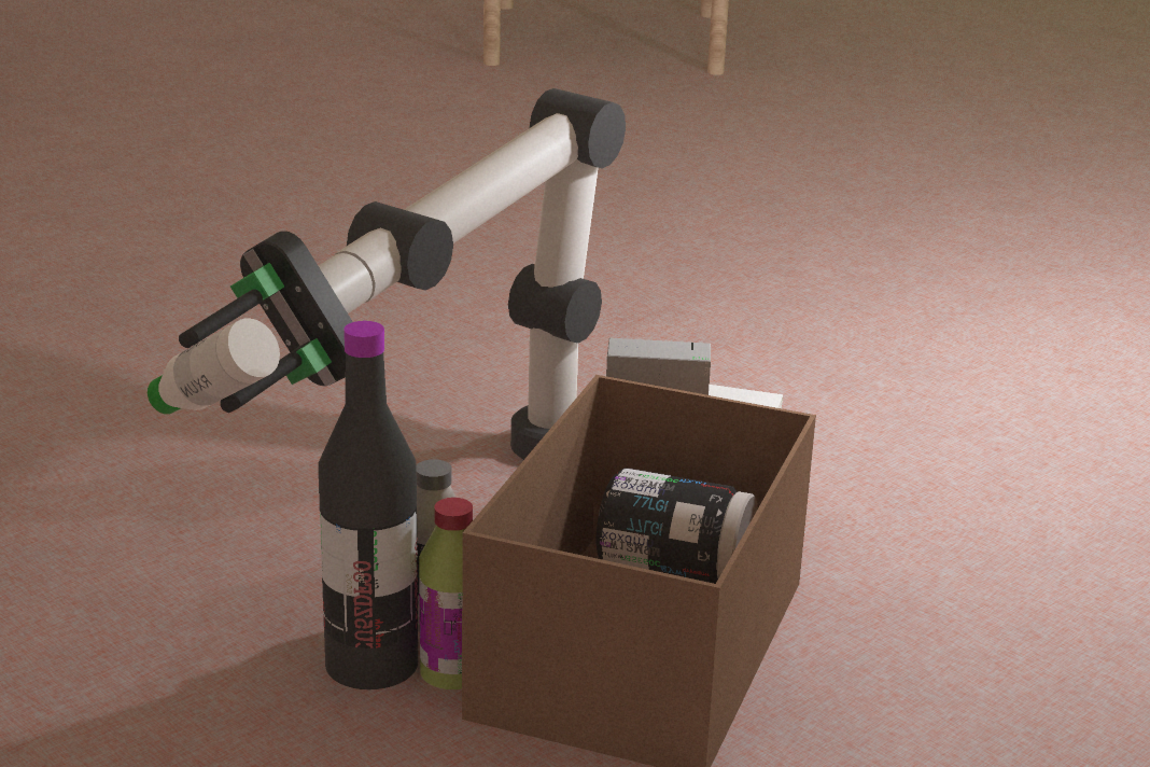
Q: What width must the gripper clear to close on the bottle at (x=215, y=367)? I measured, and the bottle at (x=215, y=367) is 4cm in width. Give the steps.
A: Real size ≈ 4.0 cm (as stated)
No estimate is needed, so the answer is 4.0 cm.
